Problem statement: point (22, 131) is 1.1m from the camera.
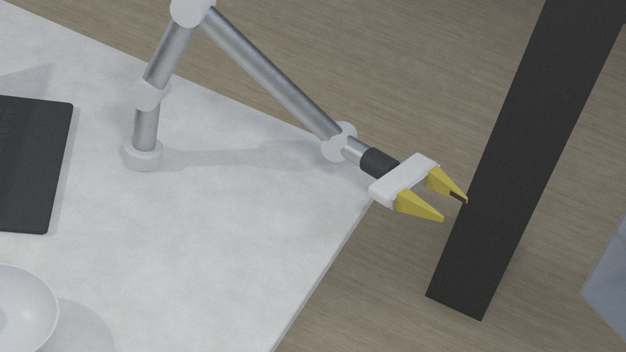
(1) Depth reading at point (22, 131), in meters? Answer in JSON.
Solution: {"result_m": 1.1}
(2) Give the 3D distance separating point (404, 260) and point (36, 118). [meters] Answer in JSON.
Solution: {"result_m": 0.9}
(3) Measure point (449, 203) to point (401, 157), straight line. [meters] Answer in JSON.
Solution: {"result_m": 0.2}
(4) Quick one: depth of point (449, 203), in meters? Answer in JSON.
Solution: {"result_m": 2}
